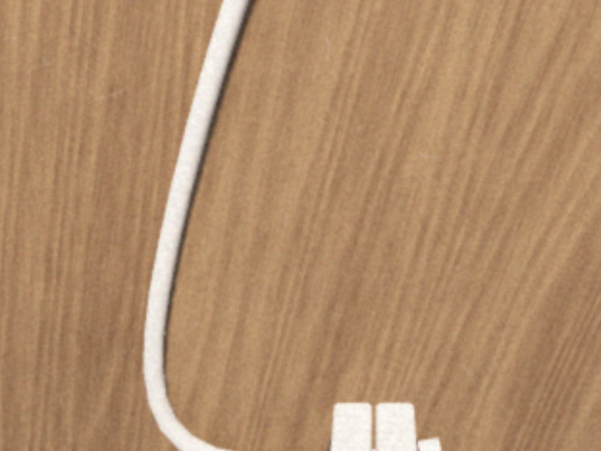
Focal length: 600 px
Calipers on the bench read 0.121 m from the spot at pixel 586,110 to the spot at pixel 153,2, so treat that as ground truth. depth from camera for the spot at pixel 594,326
0.194 m
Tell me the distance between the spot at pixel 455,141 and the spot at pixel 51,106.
0.112 m
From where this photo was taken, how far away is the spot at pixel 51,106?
0.17 m
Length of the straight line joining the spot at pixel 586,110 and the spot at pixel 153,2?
0.121 m
